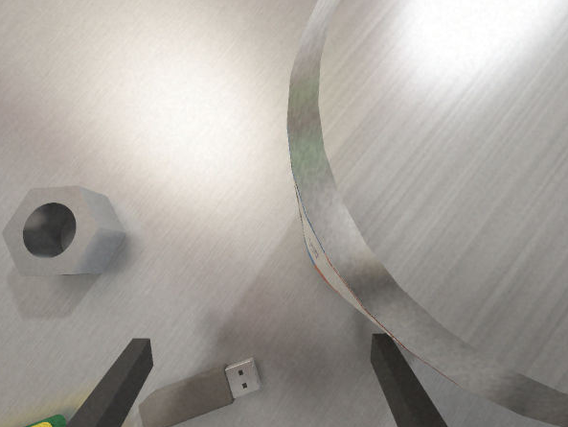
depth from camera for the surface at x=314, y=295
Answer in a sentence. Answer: Measured from the camera, the surface at x=314, y=295 is 0.138 m away.
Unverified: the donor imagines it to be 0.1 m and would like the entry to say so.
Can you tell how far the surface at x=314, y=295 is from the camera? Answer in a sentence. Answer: The camera sees the surface at x=314, y=295 at a depth of 0.138 m.
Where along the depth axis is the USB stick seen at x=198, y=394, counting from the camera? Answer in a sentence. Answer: The USB stick seen at x=198, y=394 sits 0.127 m from the camera.
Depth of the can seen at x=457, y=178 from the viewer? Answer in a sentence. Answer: The z-distance from the camera to the can seen at x=457, y=178 is 0.033 m.
